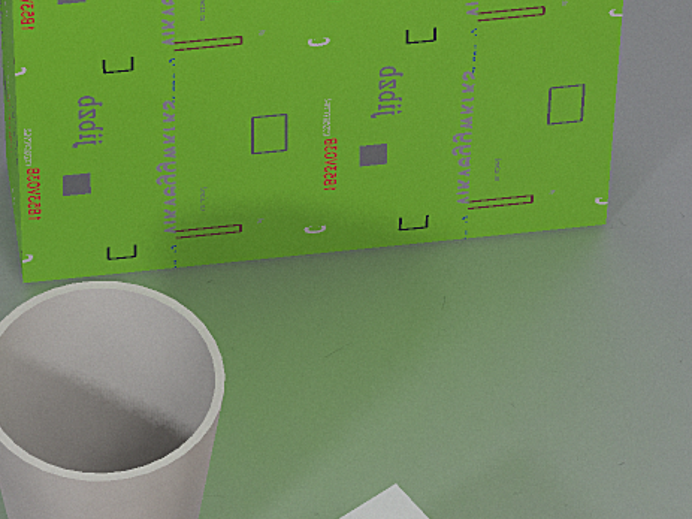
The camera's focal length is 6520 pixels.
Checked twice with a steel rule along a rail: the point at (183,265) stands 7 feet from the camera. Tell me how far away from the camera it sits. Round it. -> The point at (183,265) sits 7 feet from the camera.
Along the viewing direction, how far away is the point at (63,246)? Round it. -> The point at (63,246) has a depth from the camera of 7 feet.
